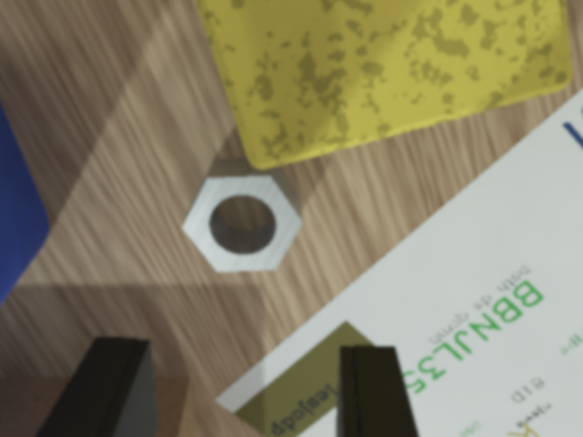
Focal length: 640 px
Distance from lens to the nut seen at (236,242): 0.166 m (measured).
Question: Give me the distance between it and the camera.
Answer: Based on your figure, 0.166 m.

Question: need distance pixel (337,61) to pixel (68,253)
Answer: It comes to 0.1 m.

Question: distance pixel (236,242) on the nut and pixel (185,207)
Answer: It comes to 0.017 m.

